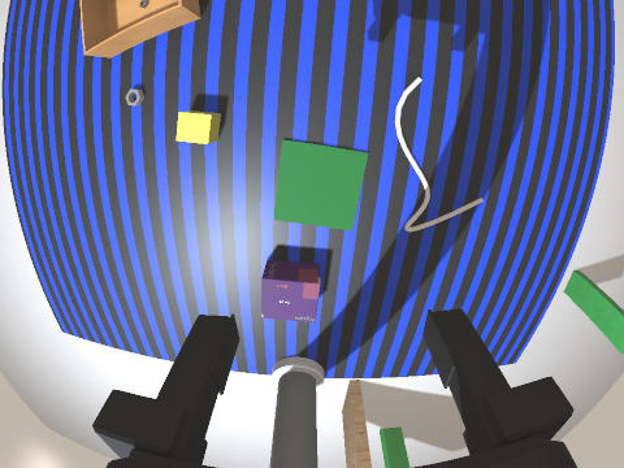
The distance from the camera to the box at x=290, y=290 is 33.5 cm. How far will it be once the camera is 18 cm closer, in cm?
15.5 cm
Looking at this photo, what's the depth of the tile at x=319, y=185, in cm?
32.3 cm
